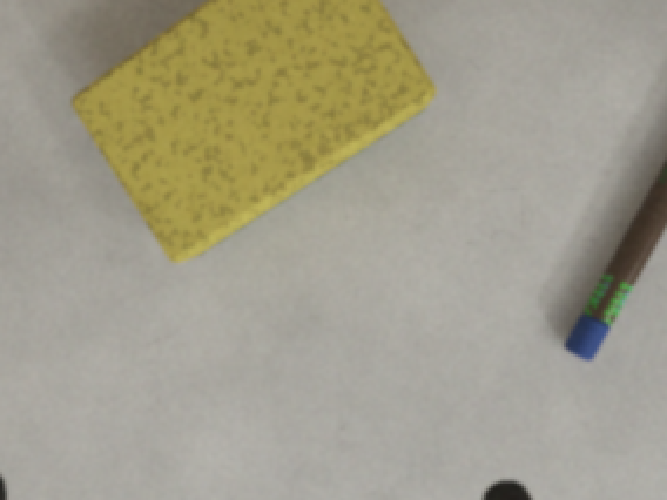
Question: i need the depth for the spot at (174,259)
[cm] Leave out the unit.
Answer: 21.1

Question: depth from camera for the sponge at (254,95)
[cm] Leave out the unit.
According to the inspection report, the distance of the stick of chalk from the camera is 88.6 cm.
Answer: 20.6

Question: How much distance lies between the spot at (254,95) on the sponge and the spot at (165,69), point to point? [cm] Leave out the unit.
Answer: 2.7

